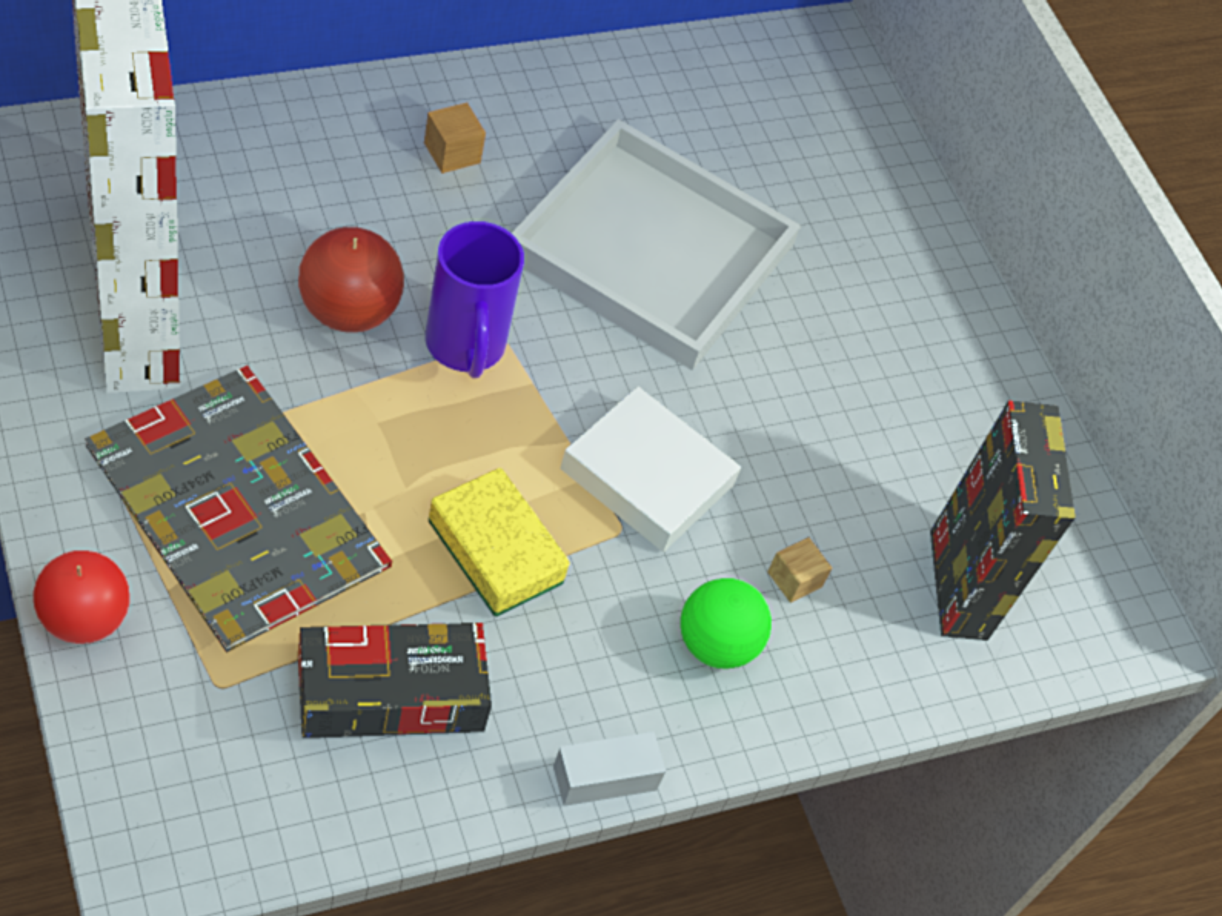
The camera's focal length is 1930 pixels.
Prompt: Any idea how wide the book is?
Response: 0.14m

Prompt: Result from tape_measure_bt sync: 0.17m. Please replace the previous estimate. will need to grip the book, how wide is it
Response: 0.17m

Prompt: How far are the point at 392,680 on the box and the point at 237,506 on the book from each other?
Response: 0.24m

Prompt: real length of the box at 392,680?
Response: 0.16m

